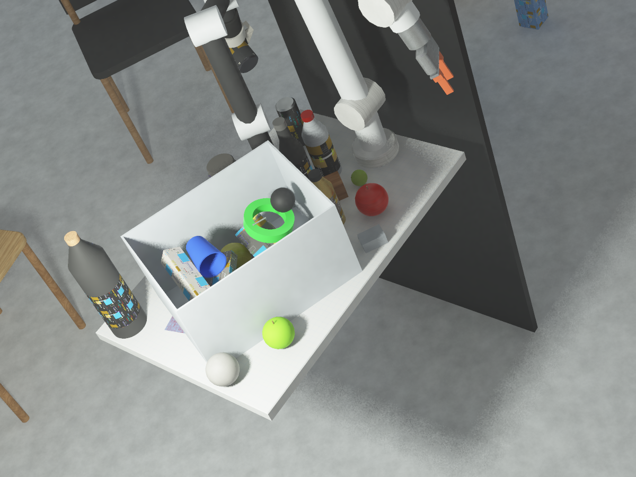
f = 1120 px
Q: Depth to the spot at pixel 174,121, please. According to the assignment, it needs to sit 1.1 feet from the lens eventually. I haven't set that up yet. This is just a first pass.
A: I'd estimate 14.6 feet.
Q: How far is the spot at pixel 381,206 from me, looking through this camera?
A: That's 8.5 feet.
